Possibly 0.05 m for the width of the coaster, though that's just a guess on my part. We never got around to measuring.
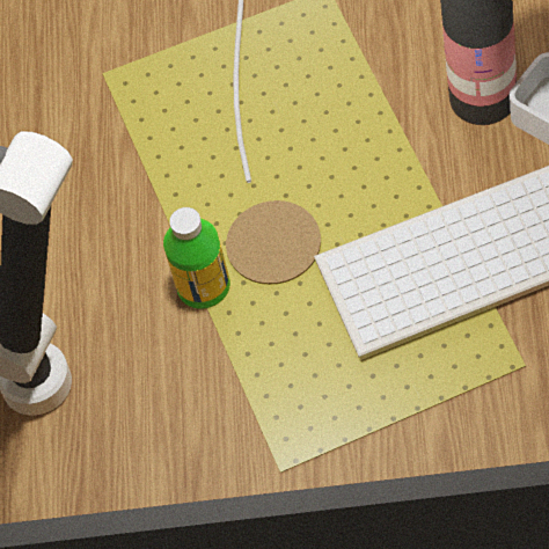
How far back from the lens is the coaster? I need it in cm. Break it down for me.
Physical span ≈ 10.0 cm
Opposite edges: (226, 242), (320, 242)
Span in pixels = 320 − 226 = 94 px
Focal length ≈ 2320 px
Depth = focal length × physical span ÷ span in pixels = 2320 × 10.0 ÷ 94 = 246.8 cm
